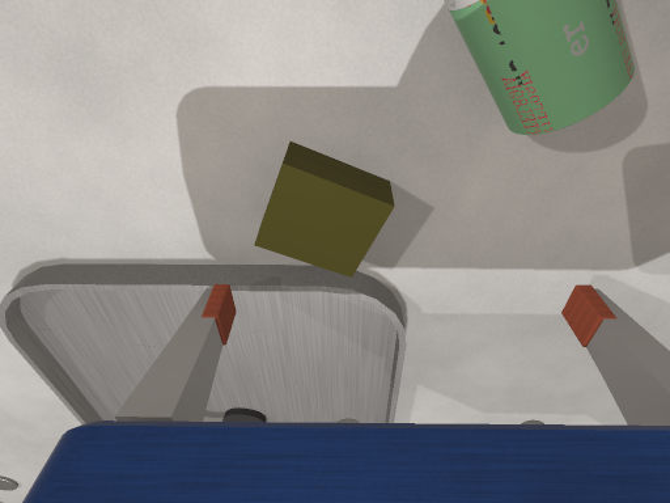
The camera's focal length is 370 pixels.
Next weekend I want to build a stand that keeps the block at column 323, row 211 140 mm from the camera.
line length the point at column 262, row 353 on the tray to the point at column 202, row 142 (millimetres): 96
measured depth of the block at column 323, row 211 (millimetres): 105
